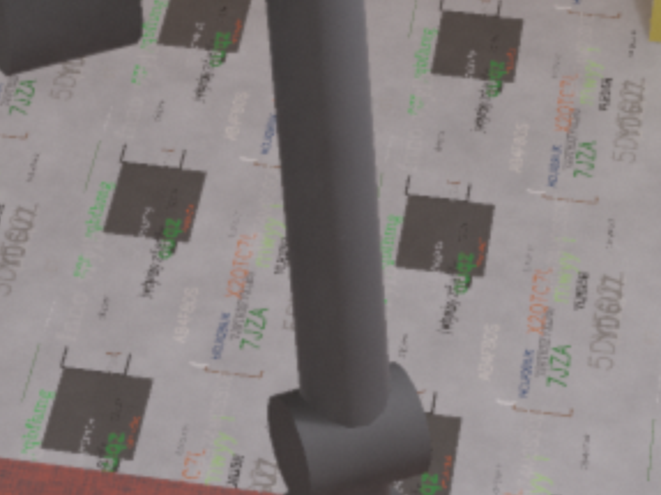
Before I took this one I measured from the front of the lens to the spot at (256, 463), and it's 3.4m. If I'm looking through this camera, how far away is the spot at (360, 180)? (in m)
1.6m.
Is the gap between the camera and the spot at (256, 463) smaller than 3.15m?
No.
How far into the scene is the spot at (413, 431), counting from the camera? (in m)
1.69m.
